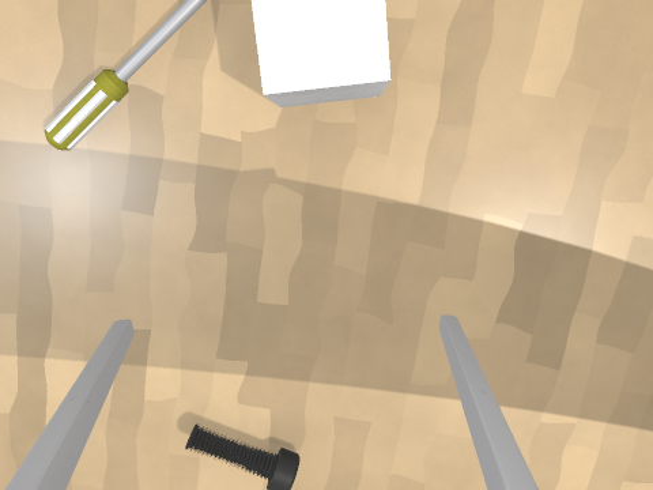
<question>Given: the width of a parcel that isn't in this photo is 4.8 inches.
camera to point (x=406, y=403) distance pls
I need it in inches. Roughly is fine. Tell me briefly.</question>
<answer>Estimated at 11 inches.</answer>
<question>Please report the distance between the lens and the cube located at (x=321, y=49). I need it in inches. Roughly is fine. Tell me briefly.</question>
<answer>7 inches, roughly.</answer>
